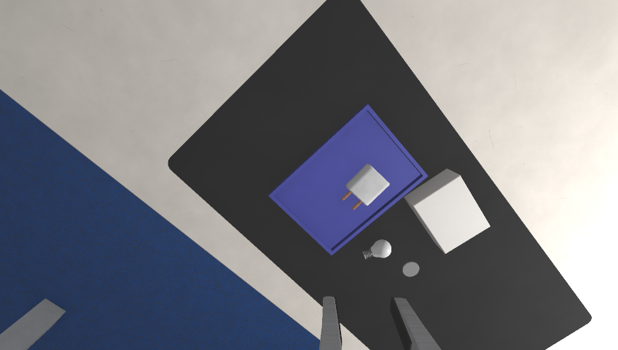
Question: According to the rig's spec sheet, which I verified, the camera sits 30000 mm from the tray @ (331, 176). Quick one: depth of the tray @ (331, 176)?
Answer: 30000 mm can't be right. It looks like about 341 mm.

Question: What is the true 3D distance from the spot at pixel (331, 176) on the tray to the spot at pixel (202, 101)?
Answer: 177 mm

